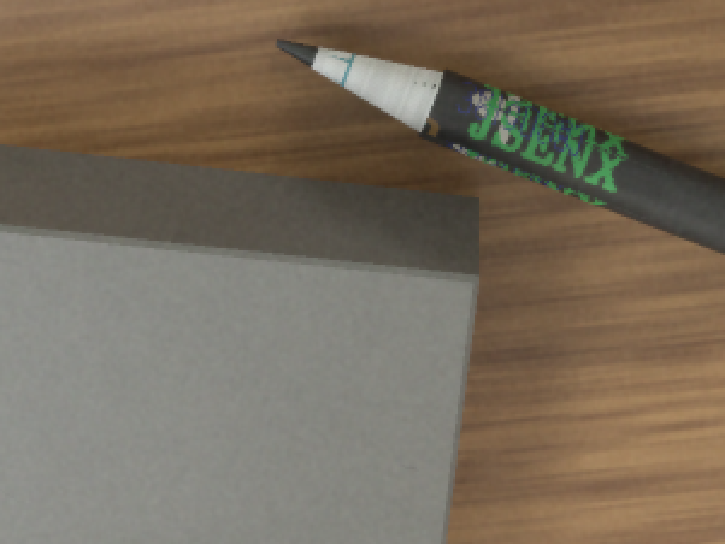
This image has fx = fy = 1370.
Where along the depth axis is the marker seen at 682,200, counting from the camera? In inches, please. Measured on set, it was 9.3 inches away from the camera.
9.3 inches
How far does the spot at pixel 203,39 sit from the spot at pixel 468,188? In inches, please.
2.1 inches
